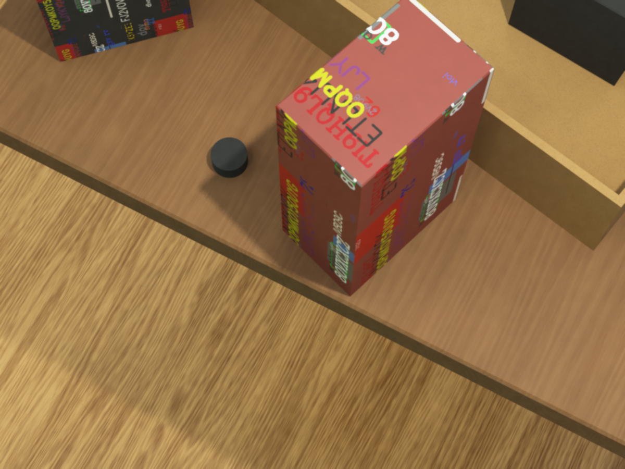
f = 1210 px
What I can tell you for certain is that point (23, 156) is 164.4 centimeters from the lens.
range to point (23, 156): 164.4 centimeters.
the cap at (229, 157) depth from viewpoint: 79.4 centimeters.
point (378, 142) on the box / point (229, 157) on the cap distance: 20 centimeters.
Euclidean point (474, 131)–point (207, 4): 24.7 centimeters.
